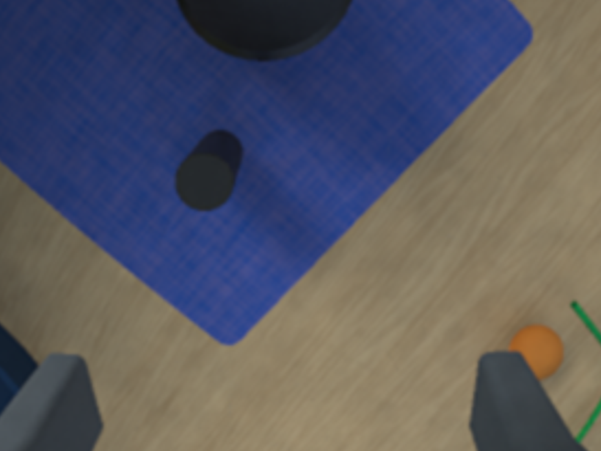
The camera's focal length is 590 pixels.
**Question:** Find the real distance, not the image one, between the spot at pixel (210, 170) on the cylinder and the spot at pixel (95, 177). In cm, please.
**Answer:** 11.8 centimeters

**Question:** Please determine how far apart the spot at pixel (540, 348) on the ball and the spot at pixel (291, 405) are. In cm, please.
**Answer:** 17.5 centimeters

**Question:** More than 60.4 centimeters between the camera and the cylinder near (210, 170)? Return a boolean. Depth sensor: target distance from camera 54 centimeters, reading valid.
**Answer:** false

